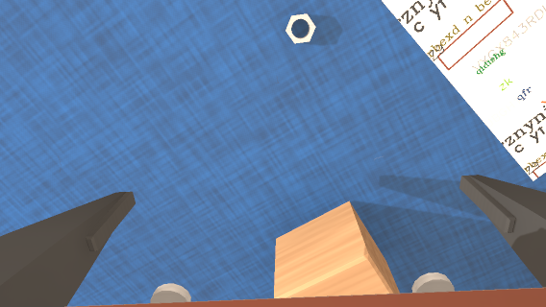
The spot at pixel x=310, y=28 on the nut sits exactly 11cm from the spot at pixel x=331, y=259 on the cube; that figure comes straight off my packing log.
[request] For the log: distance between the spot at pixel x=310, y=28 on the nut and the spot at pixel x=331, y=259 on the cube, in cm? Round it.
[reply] 11
